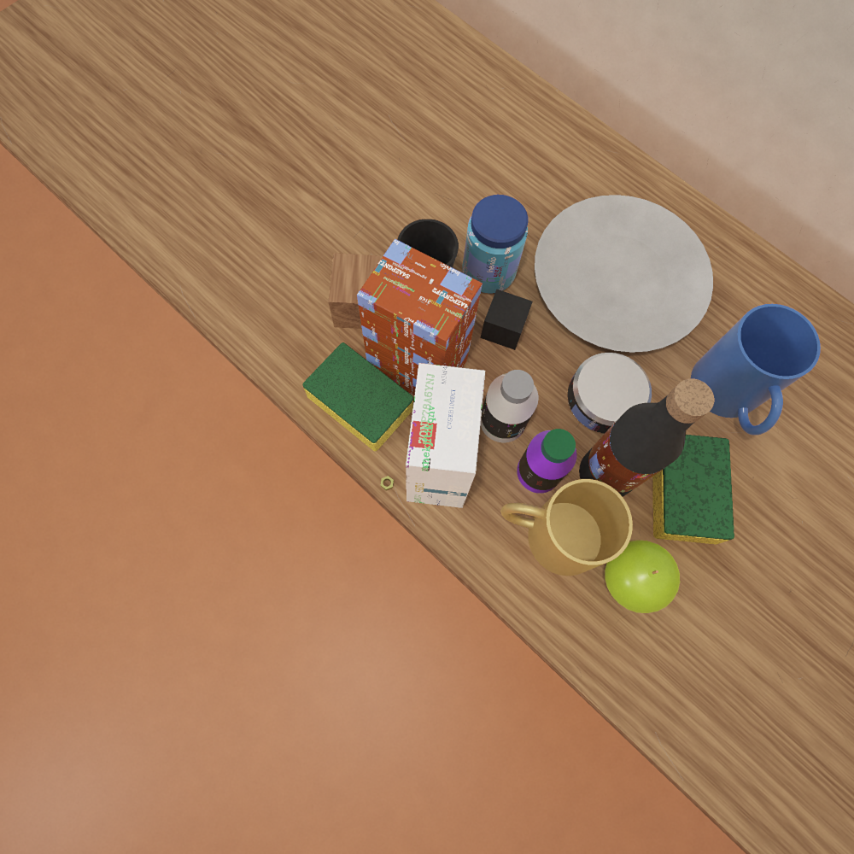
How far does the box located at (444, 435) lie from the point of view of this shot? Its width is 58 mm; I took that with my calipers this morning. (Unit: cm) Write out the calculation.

Real size = 5.8 cm (given)
Edges: (410, 431), (478, 439)
Size in pixels = √((478 − 410)² + (439 − 431)²) = 68 px
Focal length ≈ 660 px
Distance from the camera = focal length × real size / size in pixels = 660 × 5.8 / 68 = 56.3 cm
